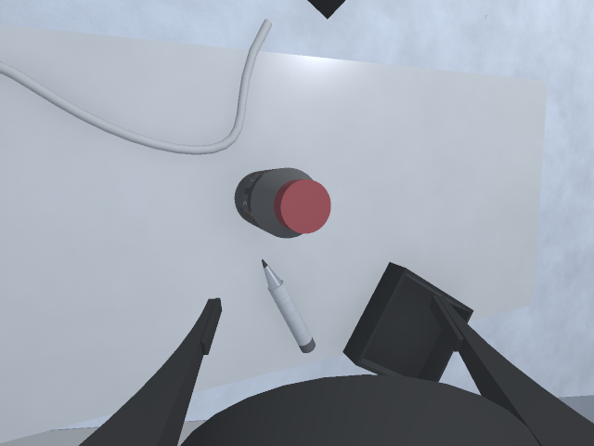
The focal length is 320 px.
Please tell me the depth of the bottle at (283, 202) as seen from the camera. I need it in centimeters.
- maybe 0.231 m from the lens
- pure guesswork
The camera depth at the bottle at (283, 202) is 17.2 centimeters.
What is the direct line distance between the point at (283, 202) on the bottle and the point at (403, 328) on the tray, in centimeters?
The 3D distance between the point at (283, 202) on the bottle and the point at (403, 328) on the tray comes to 23.3 centimeters.
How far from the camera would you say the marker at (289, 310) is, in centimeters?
The depth of the marker at (289, 310) is 27.2 centimeters.
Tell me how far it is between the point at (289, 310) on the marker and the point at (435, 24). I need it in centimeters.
The distance from the point at (289, 310) on the marker to the point at (435, 24) is 30.1 centimeters.
